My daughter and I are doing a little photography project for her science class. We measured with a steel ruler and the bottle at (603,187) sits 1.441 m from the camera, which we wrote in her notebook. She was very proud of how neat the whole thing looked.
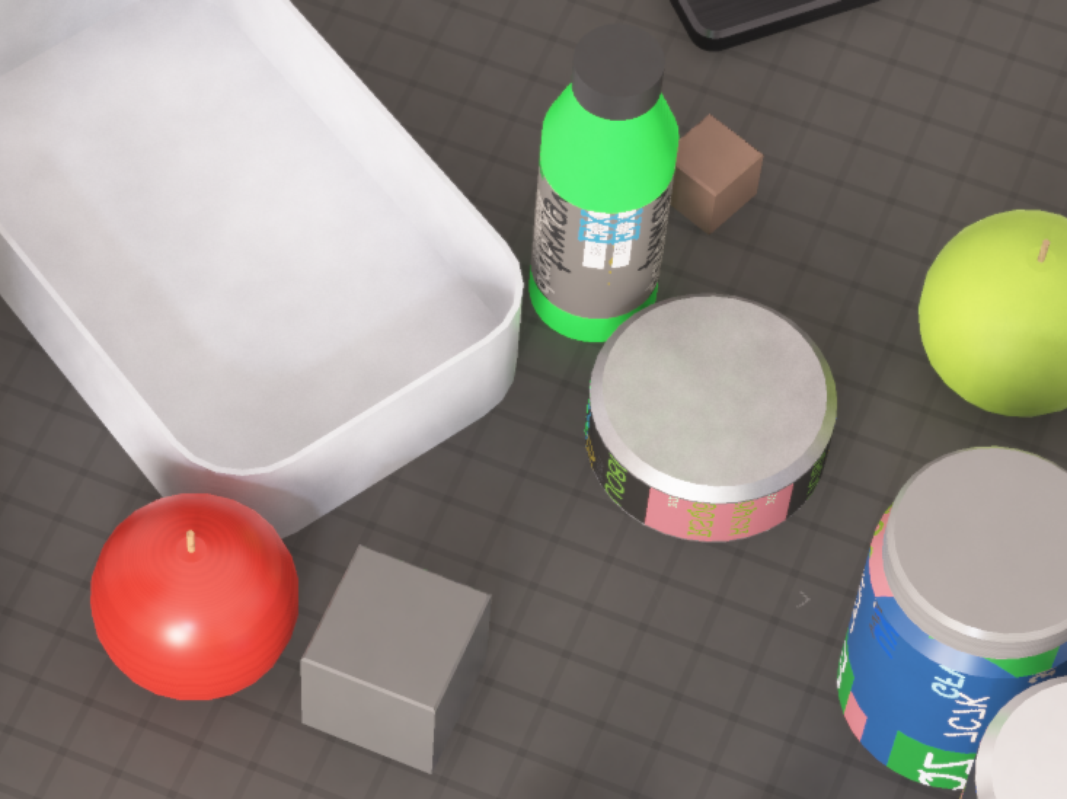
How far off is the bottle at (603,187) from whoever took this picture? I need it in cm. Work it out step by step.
Distance from the camera ≈ 144.1 cm (given)
There's nothing to calculate: the depth is 144.1 cm.
